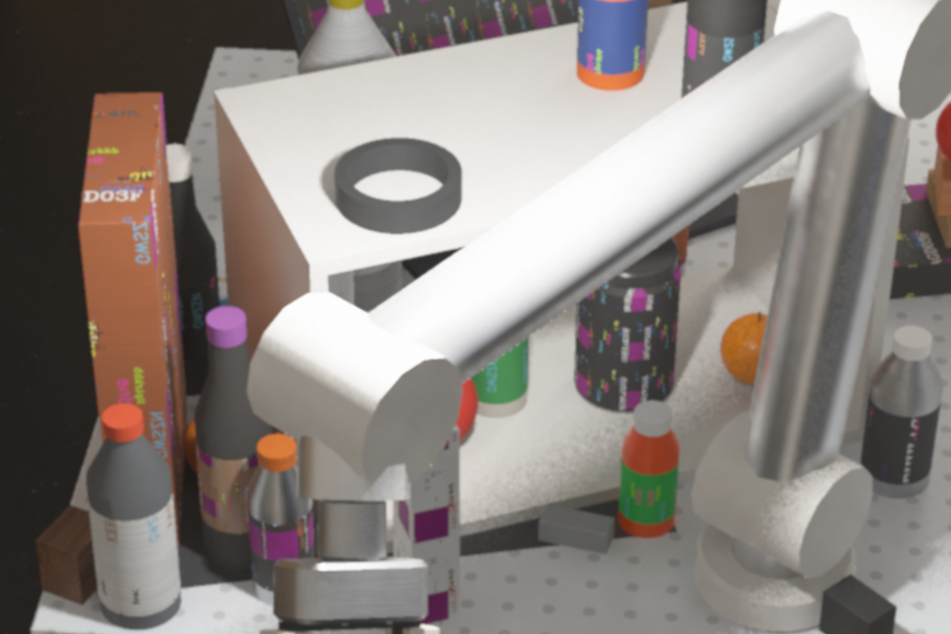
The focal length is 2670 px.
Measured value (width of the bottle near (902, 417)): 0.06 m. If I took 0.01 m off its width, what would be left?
0.05 m
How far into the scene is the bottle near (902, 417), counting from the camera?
2.28 m
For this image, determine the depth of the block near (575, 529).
2.27 m
